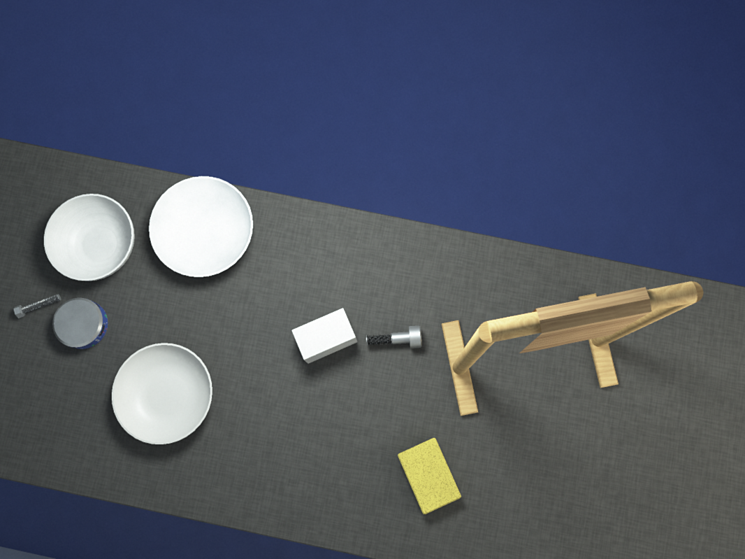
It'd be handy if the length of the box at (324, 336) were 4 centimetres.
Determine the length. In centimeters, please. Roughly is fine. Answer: 9 centimetres
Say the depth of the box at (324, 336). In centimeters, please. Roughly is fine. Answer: 136 centimetres
